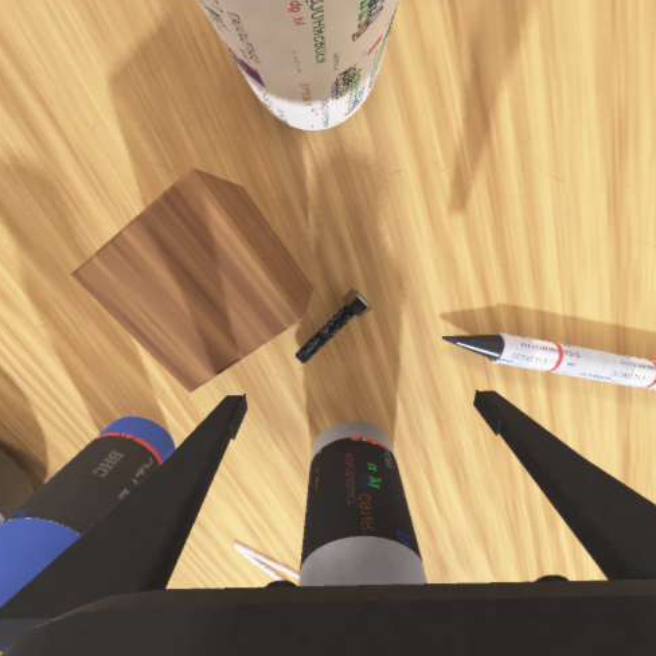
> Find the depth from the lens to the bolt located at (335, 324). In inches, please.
5.8 inches.
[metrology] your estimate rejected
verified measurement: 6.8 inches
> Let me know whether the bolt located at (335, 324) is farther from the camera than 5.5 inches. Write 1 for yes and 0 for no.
1
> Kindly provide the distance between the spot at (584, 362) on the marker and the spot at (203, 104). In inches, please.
9.6 inches.
